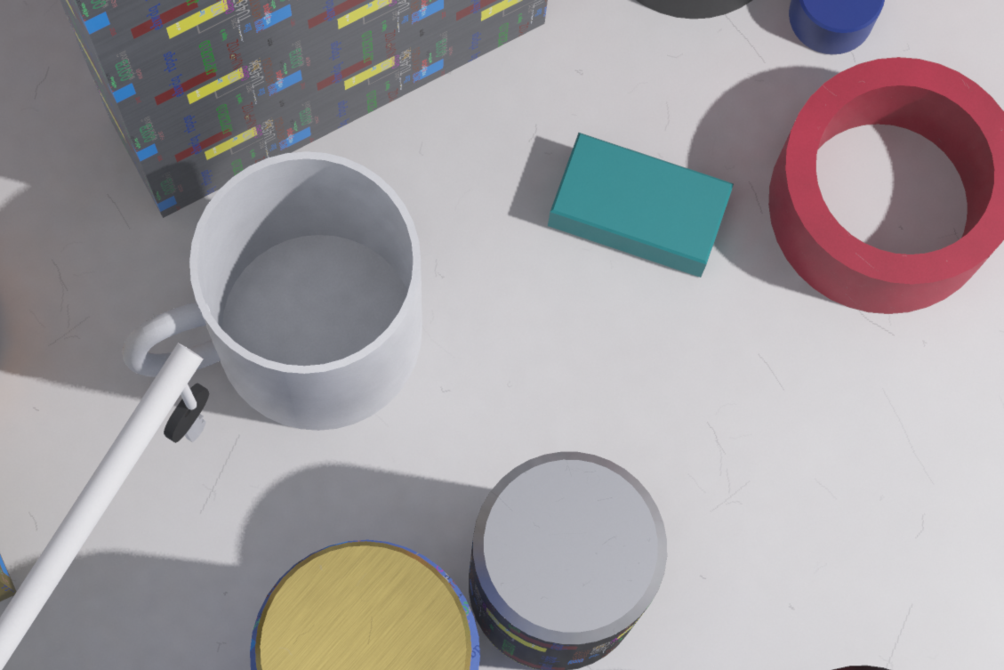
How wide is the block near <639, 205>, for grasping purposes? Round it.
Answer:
4 cm.
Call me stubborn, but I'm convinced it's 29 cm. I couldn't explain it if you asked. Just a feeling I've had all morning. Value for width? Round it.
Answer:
4 cm.
